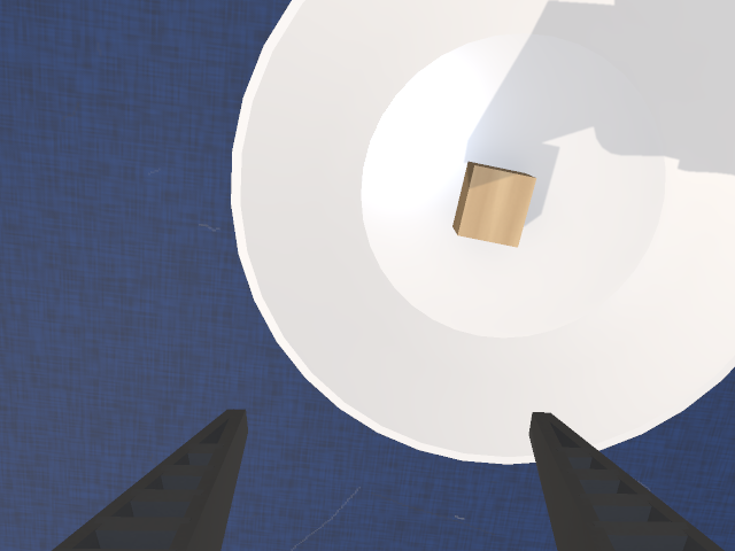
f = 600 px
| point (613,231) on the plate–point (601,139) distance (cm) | 3.3 |
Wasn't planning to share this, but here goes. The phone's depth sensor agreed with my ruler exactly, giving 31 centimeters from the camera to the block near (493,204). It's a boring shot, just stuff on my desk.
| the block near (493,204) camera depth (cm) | 31 |
